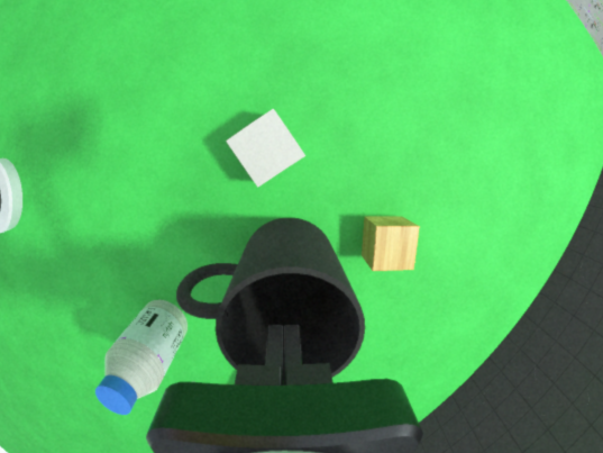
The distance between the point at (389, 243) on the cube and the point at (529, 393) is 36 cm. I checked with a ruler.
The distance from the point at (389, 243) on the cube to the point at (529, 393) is 36 cm.
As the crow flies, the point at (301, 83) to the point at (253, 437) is 18 cm.
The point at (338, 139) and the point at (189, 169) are 10 cm apart.
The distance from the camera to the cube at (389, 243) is 17 cm.
